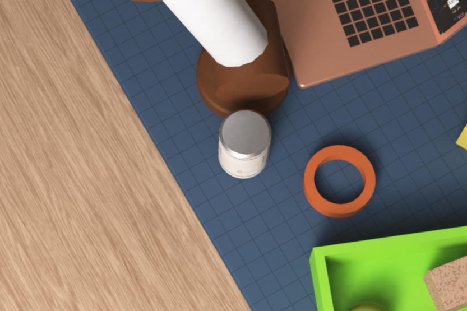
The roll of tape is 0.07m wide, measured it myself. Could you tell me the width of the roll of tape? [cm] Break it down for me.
Actual span ≈ 7.0 cm (given)
So the width is 7.0 cm.
